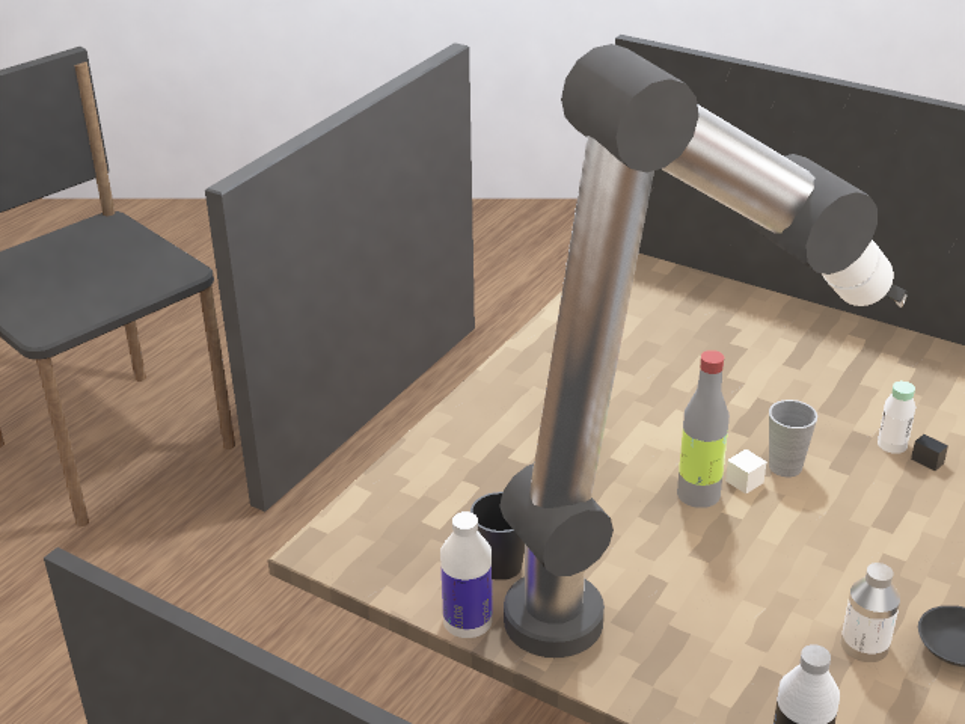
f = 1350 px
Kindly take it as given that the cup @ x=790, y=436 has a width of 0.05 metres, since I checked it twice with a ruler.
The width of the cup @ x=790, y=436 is 0.05 metres.
